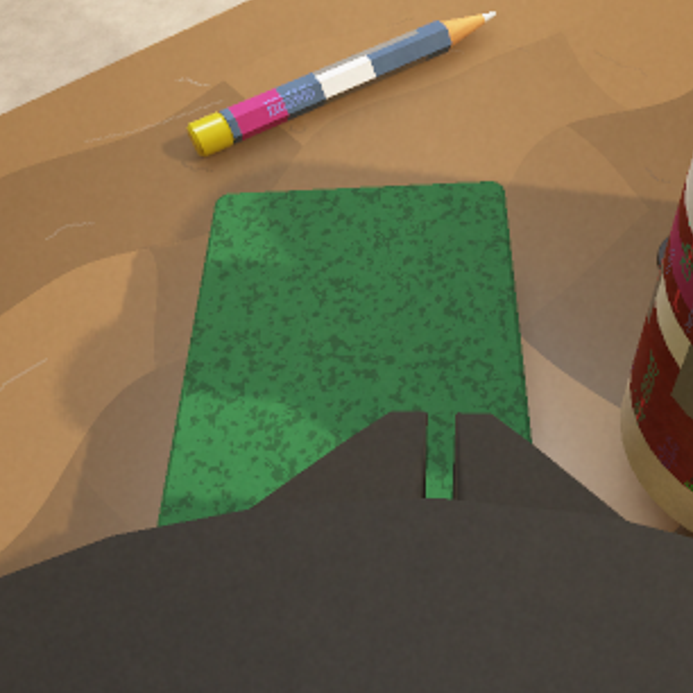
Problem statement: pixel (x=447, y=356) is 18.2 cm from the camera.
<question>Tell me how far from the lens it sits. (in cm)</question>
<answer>18.2 cm.</answer>
